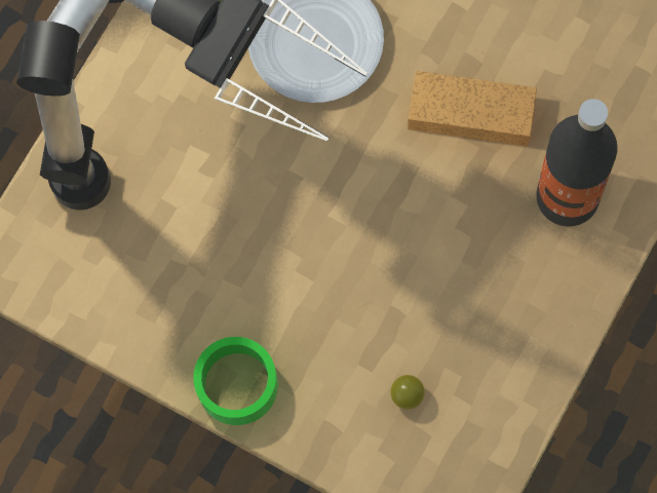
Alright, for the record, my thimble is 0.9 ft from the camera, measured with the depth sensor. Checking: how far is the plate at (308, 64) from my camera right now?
7.9 ft.
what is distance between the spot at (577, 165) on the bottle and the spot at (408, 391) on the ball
1.1 ft.
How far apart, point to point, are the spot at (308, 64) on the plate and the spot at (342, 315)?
1 ft.
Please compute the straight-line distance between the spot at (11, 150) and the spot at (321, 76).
2.9 ft.
